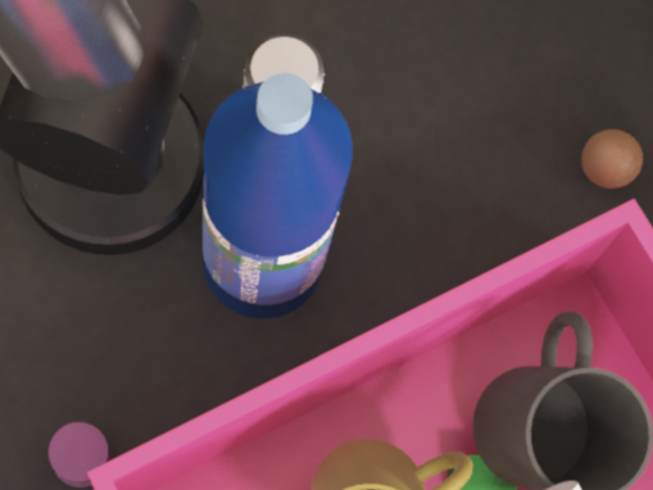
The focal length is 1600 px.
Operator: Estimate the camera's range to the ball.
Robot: 114.3 cm
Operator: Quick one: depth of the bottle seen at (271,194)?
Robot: 92.2 cm
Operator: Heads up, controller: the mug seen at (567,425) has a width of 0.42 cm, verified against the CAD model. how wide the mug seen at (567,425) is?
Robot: It looks closer to 10.7 cm, so I'd double-check that 0.42 cm.
